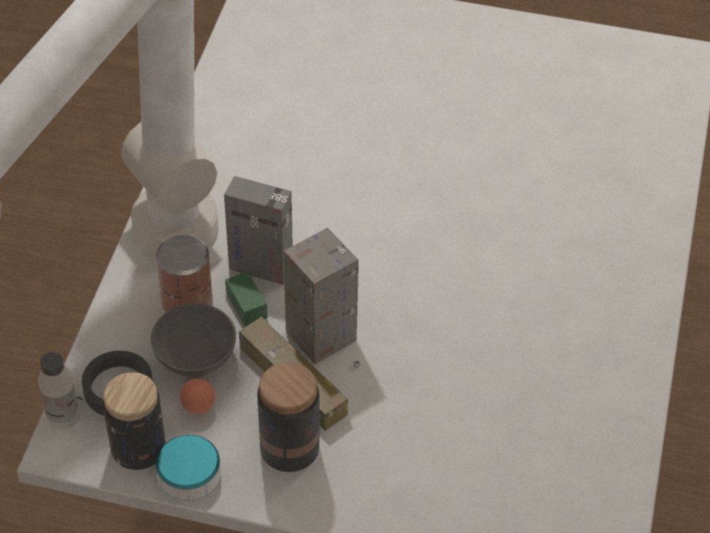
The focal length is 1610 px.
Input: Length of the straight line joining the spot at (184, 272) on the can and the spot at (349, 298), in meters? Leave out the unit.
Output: 0.2
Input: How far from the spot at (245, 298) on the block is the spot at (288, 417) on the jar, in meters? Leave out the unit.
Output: 0.3
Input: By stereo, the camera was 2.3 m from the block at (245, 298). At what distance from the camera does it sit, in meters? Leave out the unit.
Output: 2.3
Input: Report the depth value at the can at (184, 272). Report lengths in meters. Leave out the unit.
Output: 2.2
